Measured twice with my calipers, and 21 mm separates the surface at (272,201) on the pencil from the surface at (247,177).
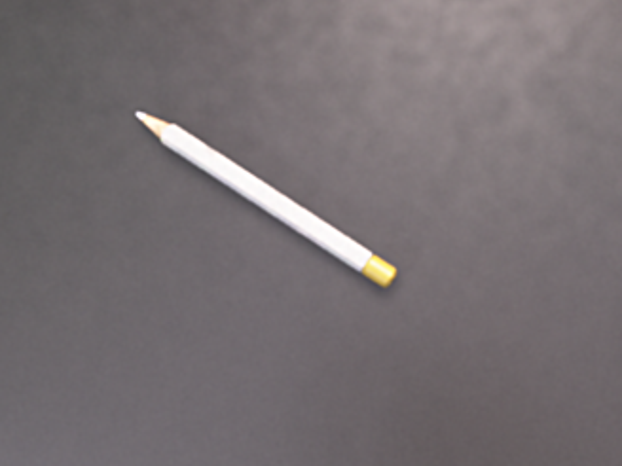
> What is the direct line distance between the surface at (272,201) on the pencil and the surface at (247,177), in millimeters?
21 mm.
